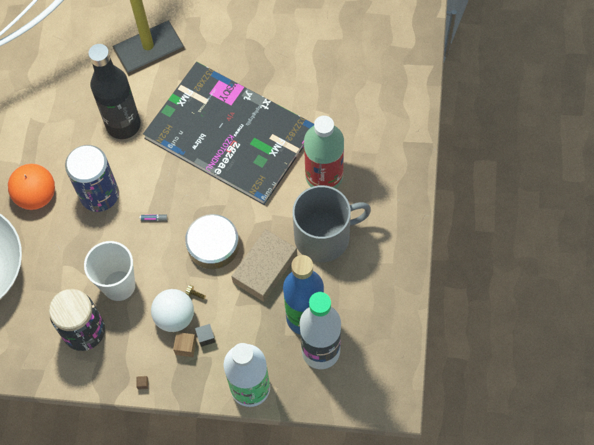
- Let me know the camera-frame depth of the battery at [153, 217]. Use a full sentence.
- The battery at [153, 217] has a depth from the camera of 6.2 feet.
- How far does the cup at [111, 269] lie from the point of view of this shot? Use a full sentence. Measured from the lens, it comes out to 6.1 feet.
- Relative to the camera, the cup at [111, 269] sits at a depth of 6.1 feet.
